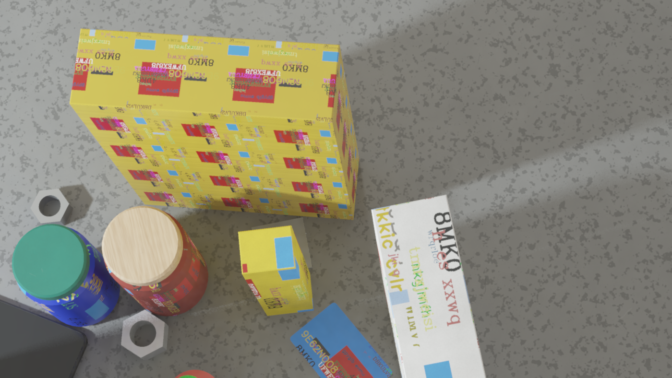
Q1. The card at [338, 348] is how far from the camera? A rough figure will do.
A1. 52 inches

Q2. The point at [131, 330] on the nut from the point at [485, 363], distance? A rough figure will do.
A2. 13 inches

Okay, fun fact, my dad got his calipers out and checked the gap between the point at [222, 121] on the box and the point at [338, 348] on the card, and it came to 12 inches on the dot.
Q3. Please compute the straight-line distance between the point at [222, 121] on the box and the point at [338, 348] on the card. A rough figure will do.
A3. 12 inches

